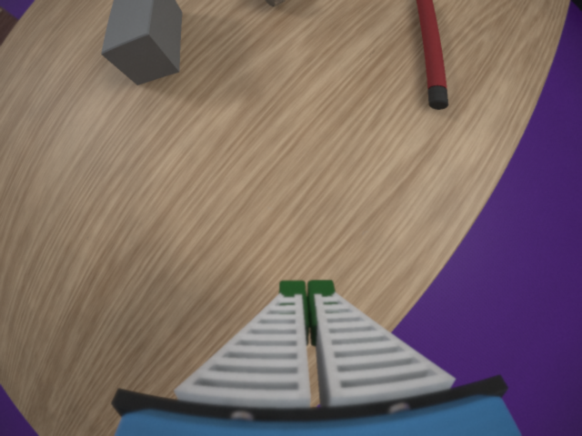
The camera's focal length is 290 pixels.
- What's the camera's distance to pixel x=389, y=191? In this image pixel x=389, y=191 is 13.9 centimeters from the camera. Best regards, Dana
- 13.9 centimeters
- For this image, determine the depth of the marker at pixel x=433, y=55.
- 13 centimeters
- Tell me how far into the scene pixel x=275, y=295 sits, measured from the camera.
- 14 centimeters
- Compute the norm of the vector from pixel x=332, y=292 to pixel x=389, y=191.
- 7.9 centimeters
